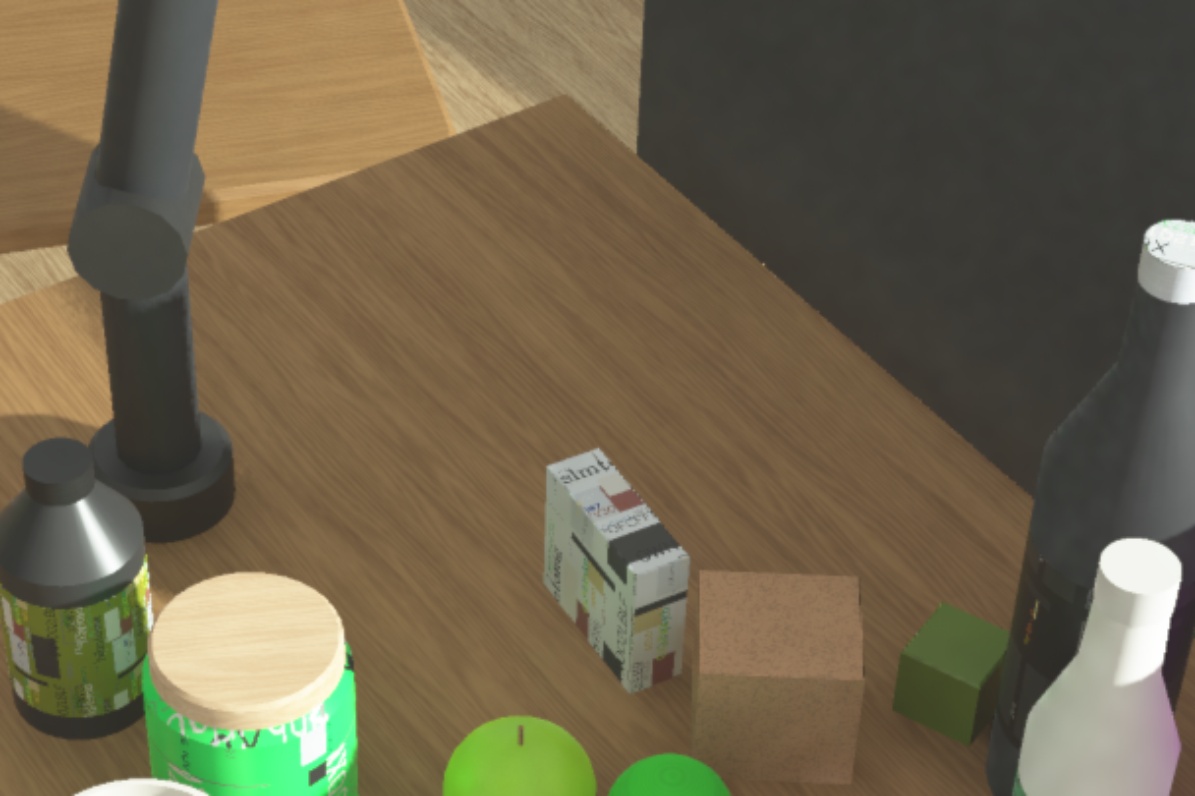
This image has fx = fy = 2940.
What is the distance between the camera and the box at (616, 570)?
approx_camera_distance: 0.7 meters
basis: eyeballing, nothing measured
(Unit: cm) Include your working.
True size ≈ 10.2 cm
Endpoints: (546, 479), (681, 653)
Size in the image = √((681 − 546)² + (653 − 479)²) = 220 px
Depth = focal length × true size ÷ size in the image = 2940 × 10.2 ÷ 220 = 136.3 cm
